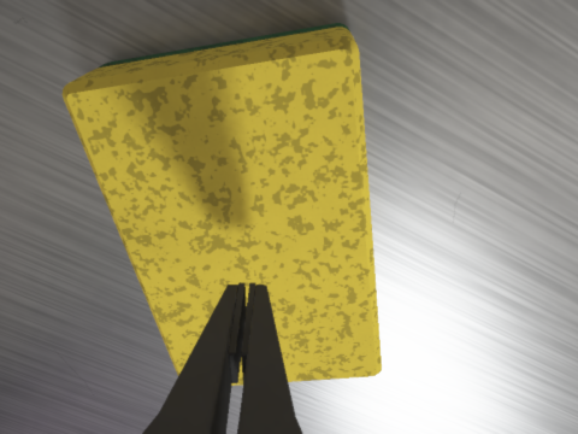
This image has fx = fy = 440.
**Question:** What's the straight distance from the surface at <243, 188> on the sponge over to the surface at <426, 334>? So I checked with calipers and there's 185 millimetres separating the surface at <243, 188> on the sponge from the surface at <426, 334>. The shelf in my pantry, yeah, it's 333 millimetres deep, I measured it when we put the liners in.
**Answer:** 185 millimetres

